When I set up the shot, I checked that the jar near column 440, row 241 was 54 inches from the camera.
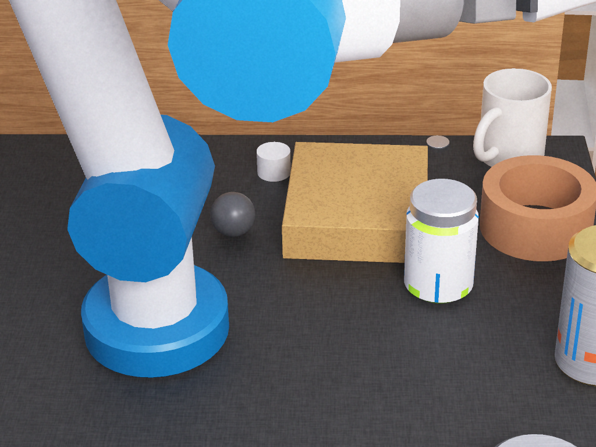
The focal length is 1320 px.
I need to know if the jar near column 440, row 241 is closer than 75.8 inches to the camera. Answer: yes
